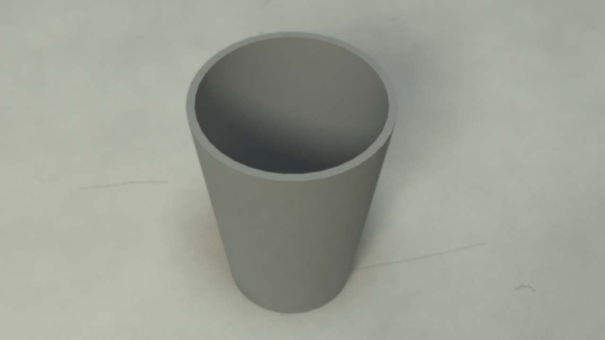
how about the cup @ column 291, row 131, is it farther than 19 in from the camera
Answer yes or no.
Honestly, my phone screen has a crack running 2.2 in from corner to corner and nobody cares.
No

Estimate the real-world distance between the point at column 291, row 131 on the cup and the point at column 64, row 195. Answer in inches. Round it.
I get 4 in.

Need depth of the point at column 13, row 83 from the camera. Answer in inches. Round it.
That's 18 in.

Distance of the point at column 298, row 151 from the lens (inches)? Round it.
Roughly 15 in.

